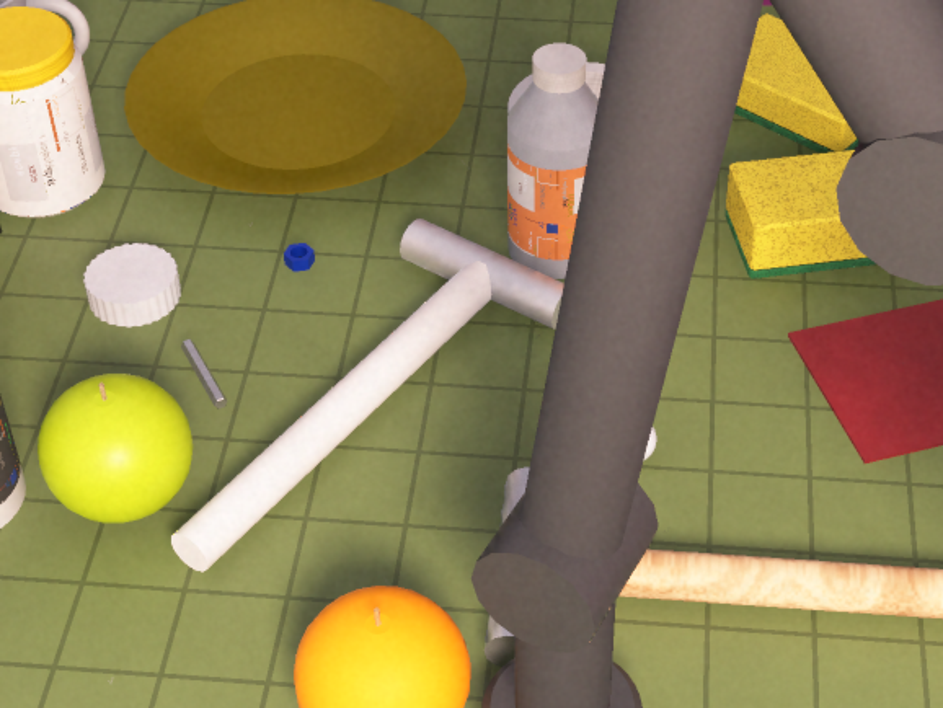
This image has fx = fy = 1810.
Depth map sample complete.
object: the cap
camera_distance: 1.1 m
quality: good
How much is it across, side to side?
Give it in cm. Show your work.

Distance from the camera ≈ 110.0 cm (your figure)
Edge pixels: (86, 294), (176, 276)
Span in the image = sqrt((176 - 86)^2 + (294 - 276)^2) = 92 px
Actual span = distance from the camera * span in the image / focal length = 110.0 * 92 / 1810 = 5.6 cm
